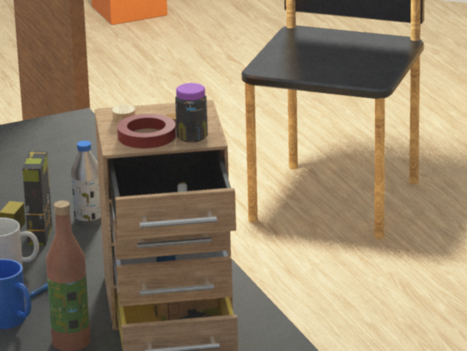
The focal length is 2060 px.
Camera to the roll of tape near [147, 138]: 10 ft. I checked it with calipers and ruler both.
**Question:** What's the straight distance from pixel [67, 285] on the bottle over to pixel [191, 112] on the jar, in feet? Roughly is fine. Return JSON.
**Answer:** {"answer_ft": 1}

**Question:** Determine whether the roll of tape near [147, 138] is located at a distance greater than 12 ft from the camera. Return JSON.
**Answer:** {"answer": false}

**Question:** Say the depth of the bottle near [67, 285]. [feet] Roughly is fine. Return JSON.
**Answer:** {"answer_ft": 10}

